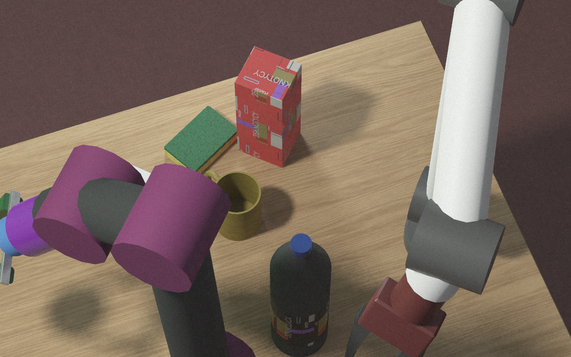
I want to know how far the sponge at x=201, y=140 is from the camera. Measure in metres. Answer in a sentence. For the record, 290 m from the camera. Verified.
290 m can't be right. It looks like about 2.7 m.
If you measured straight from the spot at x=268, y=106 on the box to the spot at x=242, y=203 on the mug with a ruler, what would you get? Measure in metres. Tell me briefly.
Estimated: 0.2 m.
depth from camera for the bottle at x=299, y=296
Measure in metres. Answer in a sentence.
That's 2.4 m.
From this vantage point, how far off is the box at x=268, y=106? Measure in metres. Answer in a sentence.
It's 2.6 m away.
